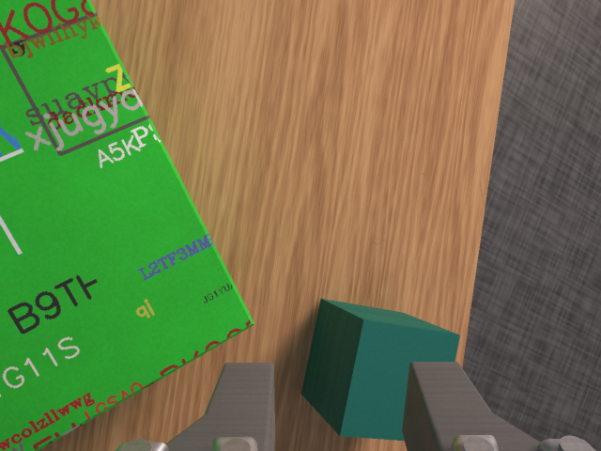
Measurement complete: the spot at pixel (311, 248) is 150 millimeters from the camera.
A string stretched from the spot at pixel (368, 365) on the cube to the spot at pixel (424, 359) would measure 16 millimeters.
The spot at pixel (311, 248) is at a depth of 150 millimeters.
